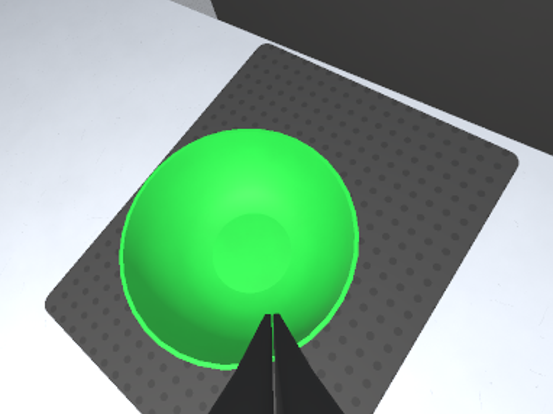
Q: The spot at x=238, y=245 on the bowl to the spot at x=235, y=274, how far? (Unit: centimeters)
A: I get 2.7cm.
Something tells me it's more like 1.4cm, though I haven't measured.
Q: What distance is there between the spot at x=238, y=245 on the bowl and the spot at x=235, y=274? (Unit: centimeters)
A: Somewhere around 2.7cm.
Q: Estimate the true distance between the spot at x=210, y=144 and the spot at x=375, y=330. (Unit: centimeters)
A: About 20.6cm.
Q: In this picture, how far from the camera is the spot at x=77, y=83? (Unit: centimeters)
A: The depth is 41.8cm.
